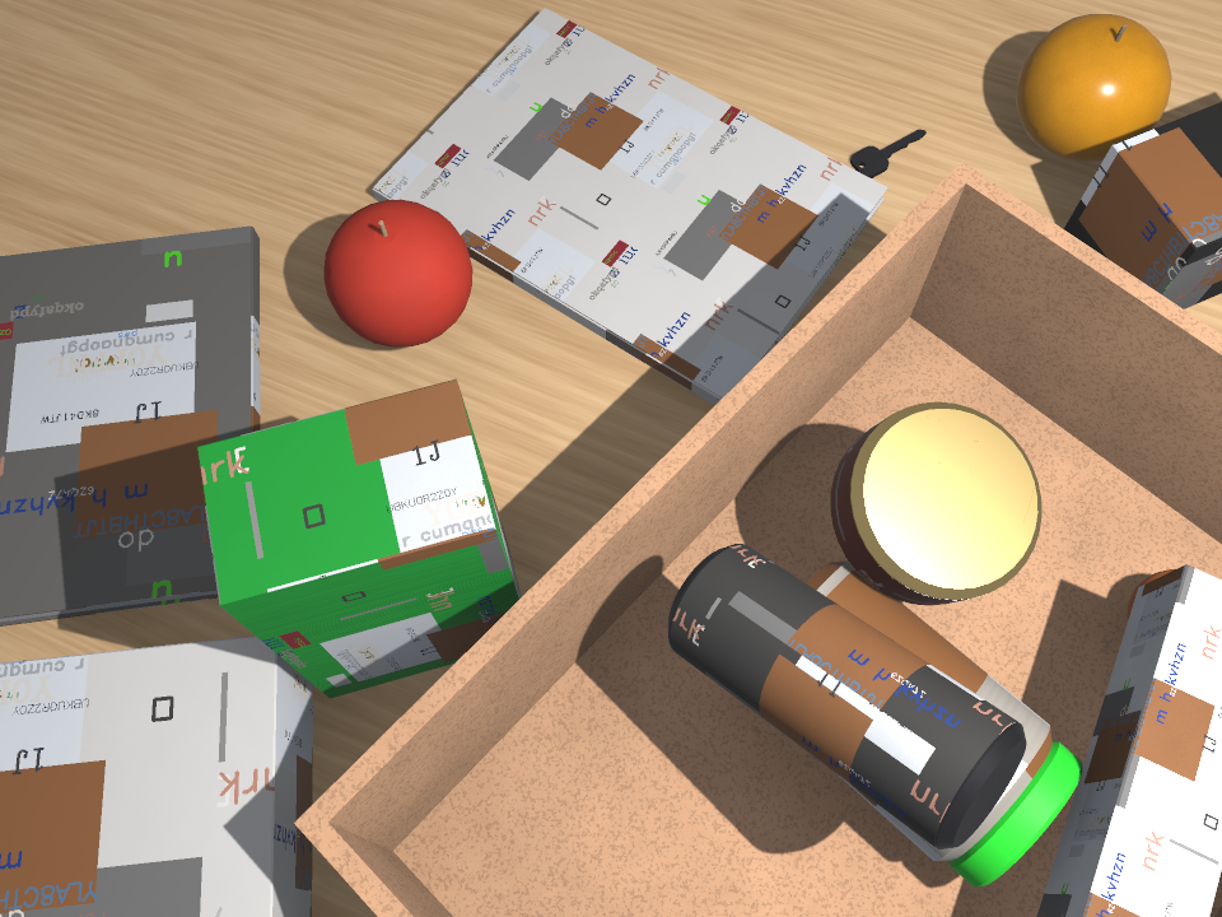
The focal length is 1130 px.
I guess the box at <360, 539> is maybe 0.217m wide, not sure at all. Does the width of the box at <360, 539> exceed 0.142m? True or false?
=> False
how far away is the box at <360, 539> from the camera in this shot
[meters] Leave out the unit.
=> 0.41
